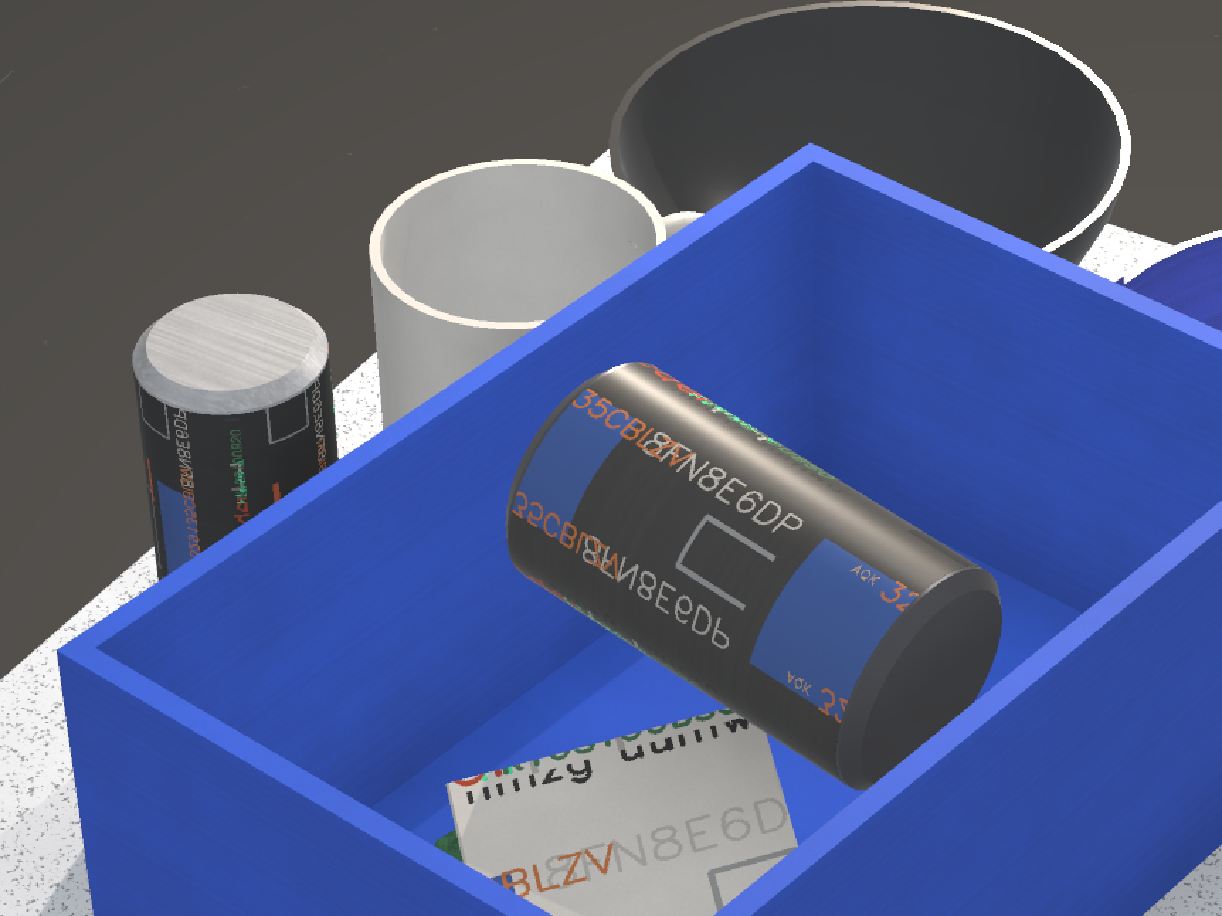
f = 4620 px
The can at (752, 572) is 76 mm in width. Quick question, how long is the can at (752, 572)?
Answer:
It's 156 mm long.
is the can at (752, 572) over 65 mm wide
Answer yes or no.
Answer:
yes
